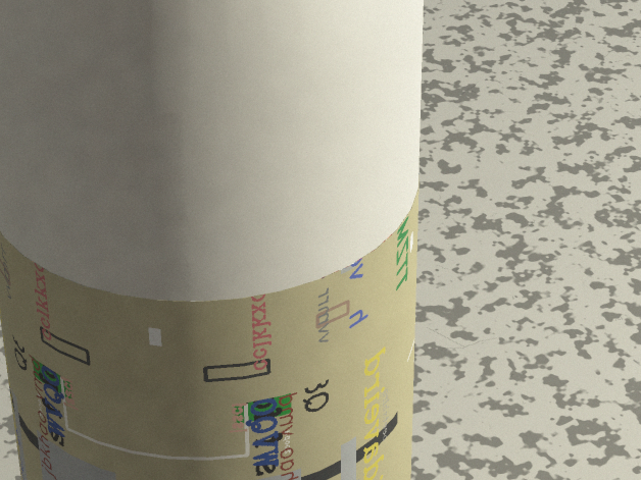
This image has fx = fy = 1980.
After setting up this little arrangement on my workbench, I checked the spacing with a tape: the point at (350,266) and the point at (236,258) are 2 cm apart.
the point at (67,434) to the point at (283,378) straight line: 3.8 cm
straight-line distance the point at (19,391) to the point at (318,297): 5.8 cm
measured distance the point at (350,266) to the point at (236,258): 2 cm
